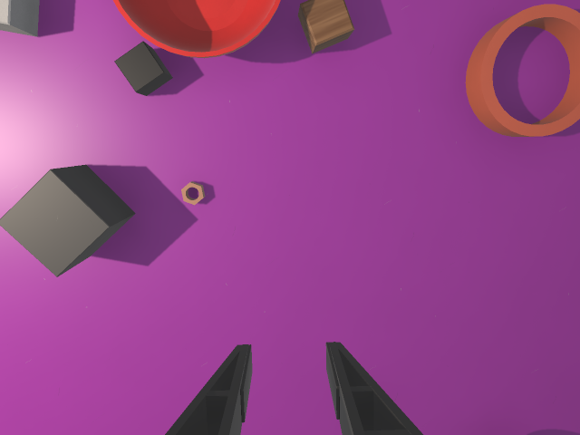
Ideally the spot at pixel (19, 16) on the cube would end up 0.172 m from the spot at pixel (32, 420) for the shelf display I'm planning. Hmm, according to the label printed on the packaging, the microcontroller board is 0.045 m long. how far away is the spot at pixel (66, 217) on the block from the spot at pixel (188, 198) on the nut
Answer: around 0.088 m
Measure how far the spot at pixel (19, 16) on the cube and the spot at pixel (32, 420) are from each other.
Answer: around 0.334 m
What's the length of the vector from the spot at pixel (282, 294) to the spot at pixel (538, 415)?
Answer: around 0.272 m
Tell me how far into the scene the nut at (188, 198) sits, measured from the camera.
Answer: around 0.324 m
